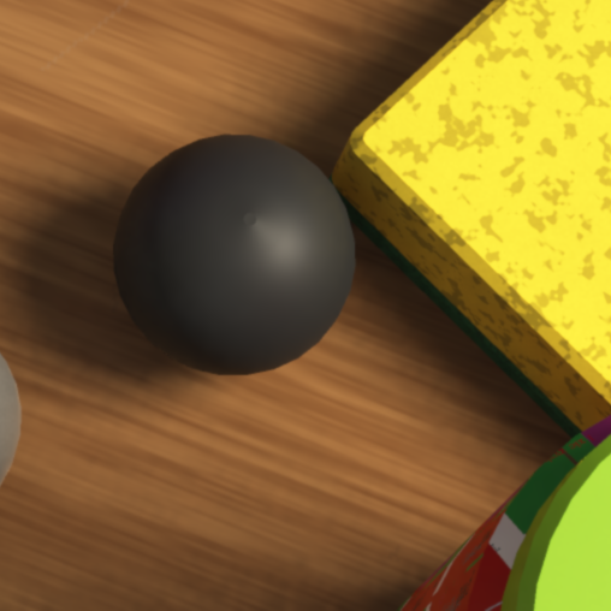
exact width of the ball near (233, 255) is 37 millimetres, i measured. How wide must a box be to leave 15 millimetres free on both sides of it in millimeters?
67 millimetres
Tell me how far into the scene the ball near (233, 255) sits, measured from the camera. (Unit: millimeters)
approx. 472 millimetres
